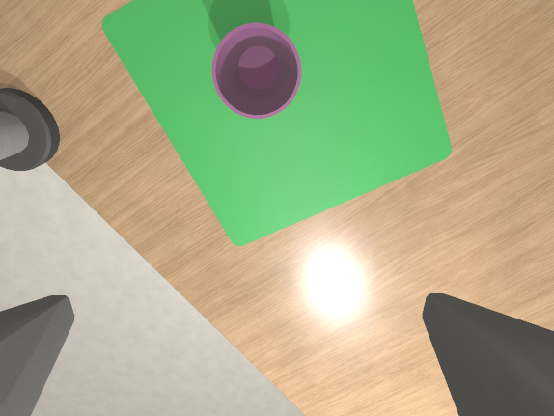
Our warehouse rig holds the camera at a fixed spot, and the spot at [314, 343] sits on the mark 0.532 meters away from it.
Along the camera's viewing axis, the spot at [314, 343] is 0.532 meters out.
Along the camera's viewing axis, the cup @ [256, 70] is 0.359 meters out.
